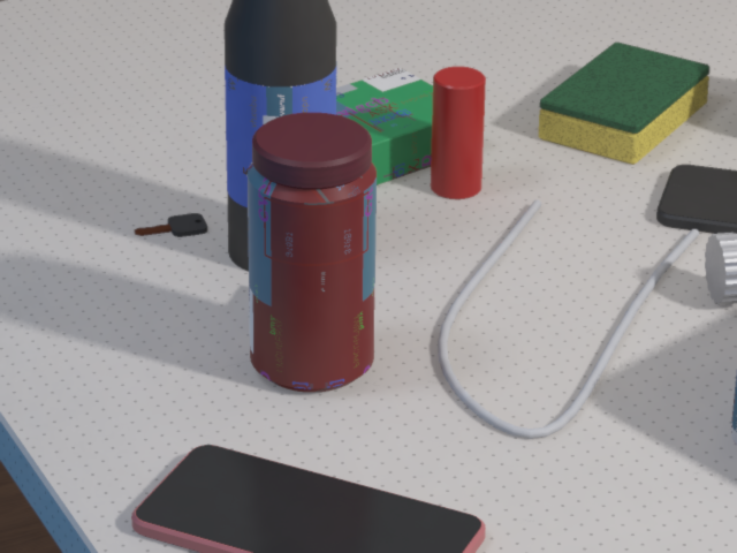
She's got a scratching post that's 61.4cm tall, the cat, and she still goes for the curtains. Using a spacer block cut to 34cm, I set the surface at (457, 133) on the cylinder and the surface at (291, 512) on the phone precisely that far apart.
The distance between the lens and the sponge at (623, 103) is 152.6cm.
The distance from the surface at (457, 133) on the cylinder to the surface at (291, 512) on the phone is 34cm.
